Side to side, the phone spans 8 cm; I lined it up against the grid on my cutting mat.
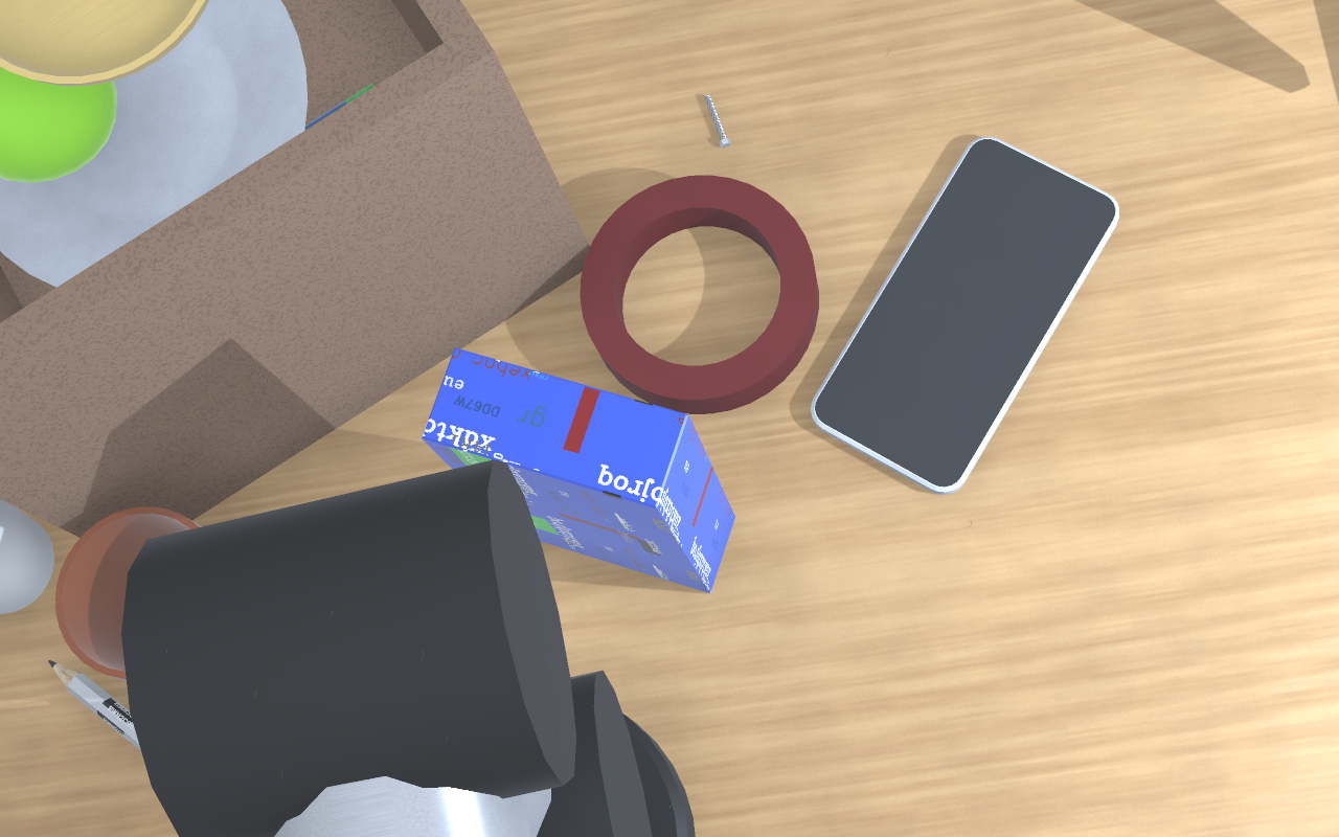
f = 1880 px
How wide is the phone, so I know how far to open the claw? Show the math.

True span ≈ 8.0 cm, as given
There's nothing to calculate: the width is 8.0 cm.
